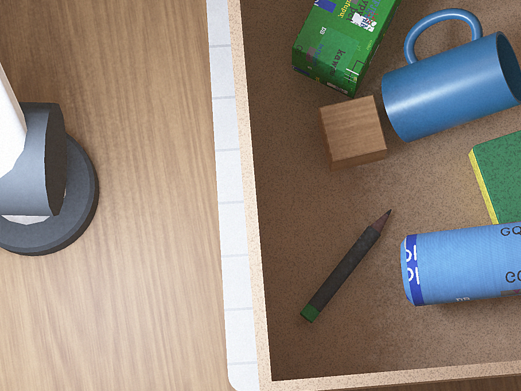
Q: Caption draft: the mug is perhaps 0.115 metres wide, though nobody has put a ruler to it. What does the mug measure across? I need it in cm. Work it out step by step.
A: Depth ≈ 109.0 cm
Endpoints: (381, 90), (511, 46)
Apparent size = sqrt((511 - 381)^2 + (90 - 46)^2) = 137 px
Focal length ≈ 1190 px
Physical size = depth * apparent size / focal length = 109.0 * 137 / 1190 = 12.5 cm
